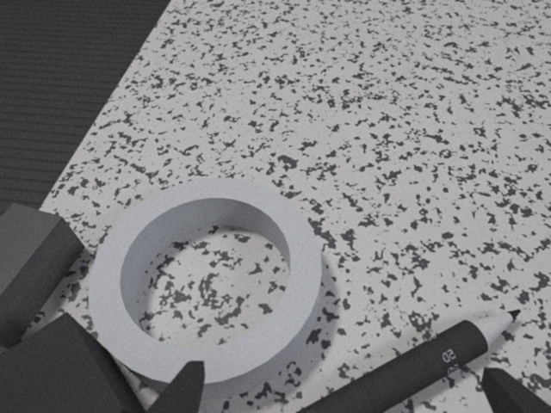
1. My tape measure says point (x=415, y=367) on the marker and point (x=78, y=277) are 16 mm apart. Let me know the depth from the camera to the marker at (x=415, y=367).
About 16.4 cm
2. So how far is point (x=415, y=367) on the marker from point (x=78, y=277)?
Roughly 16.5 cm. The 16 mm figure must have the wrong number or unit.
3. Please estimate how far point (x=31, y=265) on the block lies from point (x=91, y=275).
About 3 cm
